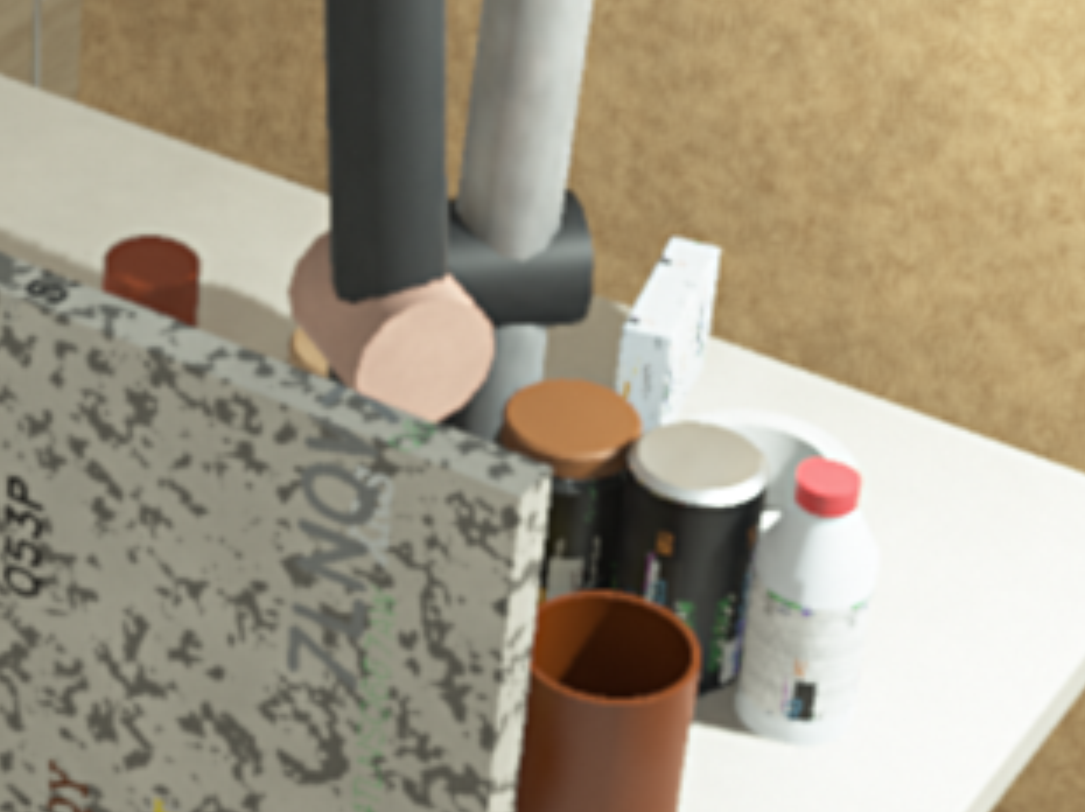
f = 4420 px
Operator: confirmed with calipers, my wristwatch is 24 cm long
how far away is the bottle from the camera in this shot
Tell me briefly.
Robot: Somewhere near 204 cm.
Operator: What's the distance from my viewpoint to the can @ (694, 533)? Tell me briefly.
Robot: 206 cm from the camera.
